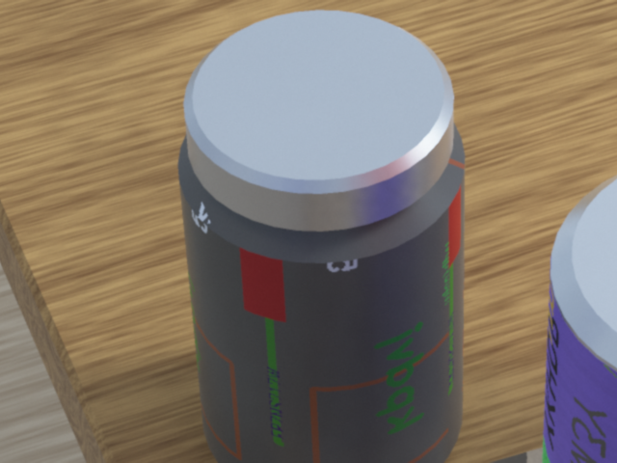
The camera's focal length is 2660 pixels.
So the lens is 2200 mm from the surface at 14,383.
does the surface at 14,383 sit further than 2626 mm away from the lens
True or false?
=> false
